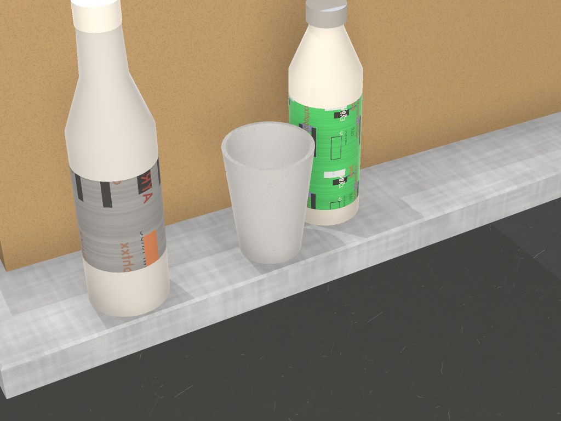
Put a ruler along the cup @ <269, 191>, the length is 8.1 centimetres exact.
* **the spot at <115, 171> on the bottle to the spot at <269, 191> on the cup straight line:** 9.4 centimetres
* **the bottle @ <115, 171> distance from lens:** 55.2 centimetres
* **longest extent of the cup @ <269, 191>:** 8.1 centimetres
